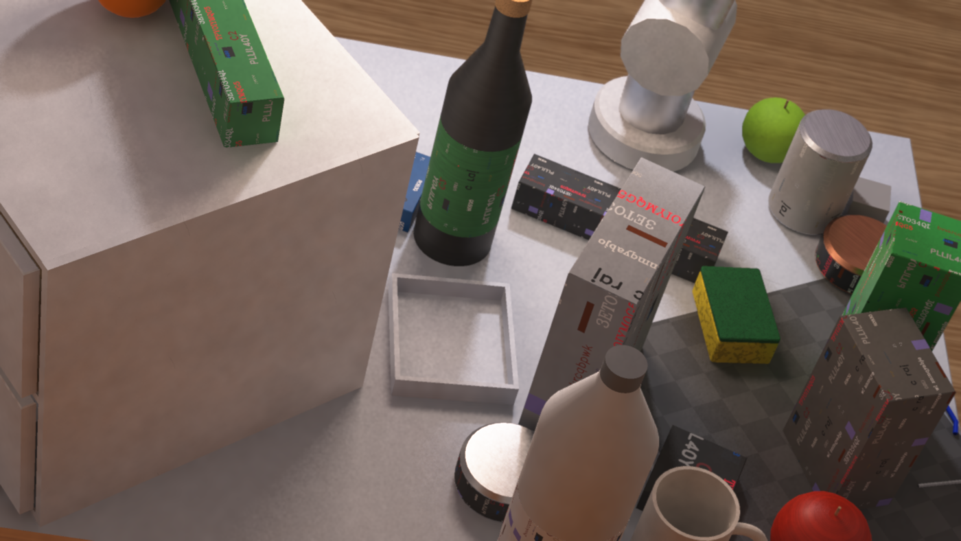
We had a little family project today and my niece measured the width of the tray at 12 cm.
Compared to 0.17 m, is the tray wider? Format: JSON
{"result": false}
